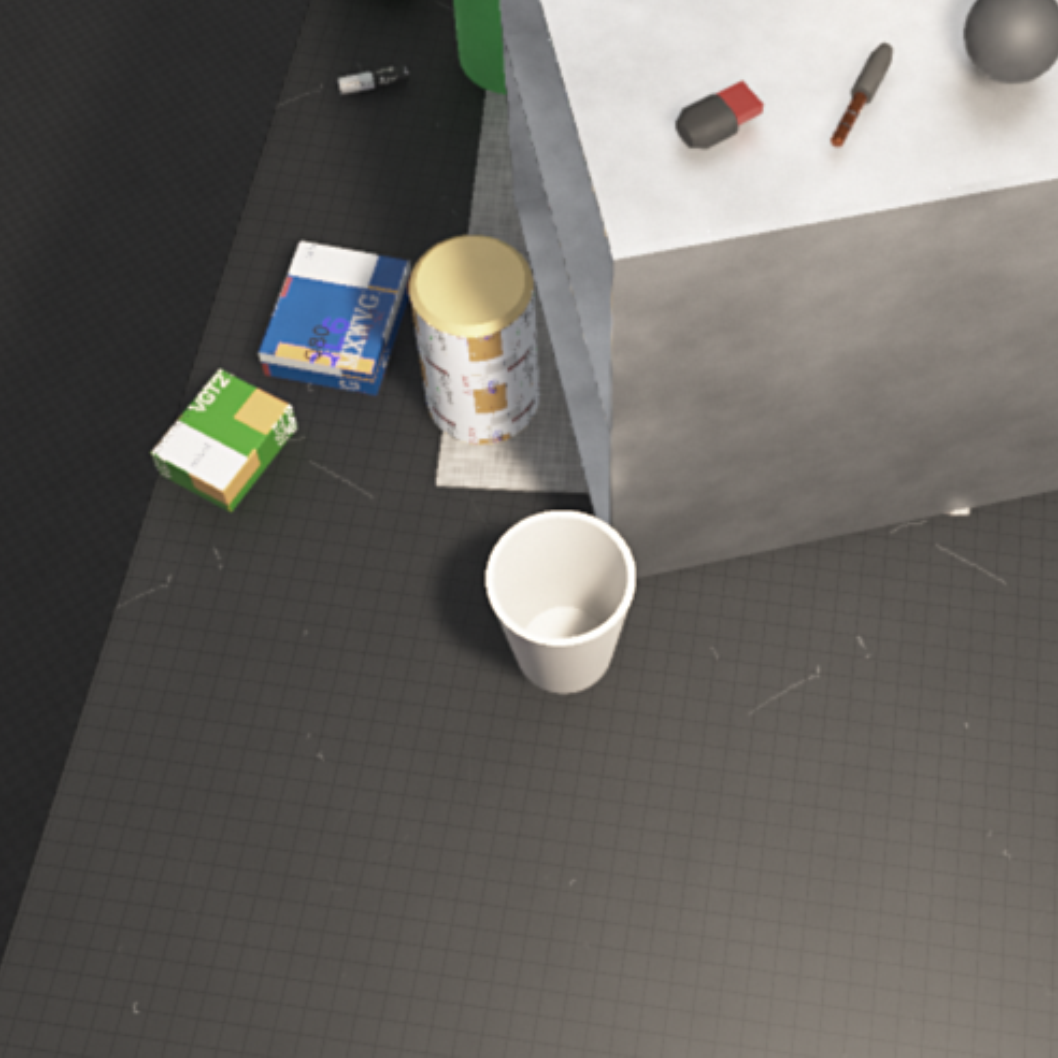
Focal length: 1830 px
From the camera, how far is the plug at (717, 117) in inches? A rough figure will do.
roughly 31 in

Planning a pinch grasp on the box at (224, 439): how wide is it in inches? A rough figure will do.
roughly 2 in

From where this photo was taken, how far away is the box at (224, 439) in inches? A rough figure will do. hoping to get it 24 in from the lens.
roughly 41 in

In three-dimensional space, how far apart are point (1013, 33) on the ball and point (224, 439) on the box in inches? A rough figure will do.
roughly 20 in

